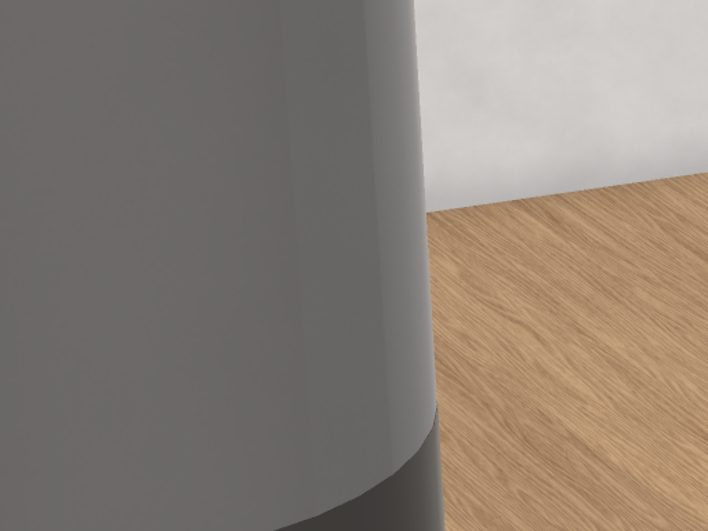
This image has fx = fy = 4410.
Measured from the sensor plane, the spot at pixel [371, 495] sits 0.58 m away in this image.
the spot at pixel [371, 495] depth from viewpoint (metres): 0.58
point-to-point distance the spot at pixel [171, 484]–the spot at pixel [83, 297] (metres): 0.028
